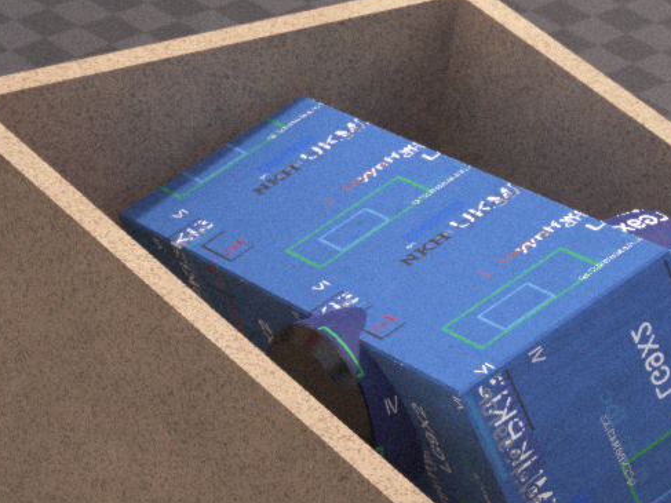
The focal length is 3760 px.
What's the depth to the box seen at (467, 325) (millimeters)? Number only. 1022
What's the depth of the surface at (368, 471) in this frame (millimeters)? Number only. 969
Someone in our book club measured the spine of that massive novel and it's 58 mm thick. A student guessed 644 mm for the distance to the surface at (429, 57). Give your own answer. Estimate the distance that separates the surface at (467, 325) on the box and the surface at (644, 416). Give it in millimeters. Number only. 54
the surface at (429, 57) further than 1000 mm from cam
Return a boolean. true
